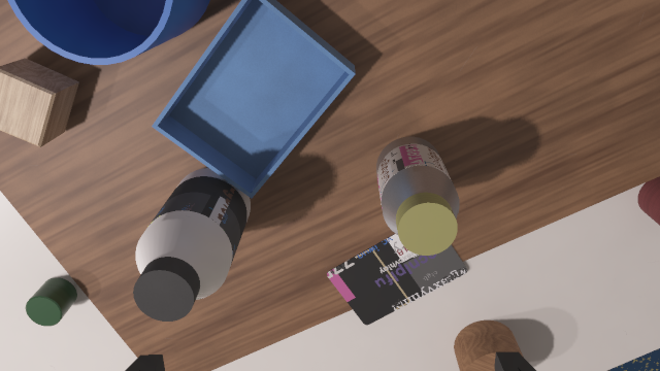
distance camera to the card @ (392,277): 39 cm
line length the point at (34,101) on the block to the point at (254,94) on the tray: 12 cm
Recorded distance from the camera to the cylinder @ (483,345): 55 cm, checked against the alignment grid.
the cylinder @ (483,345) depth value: 55 cm
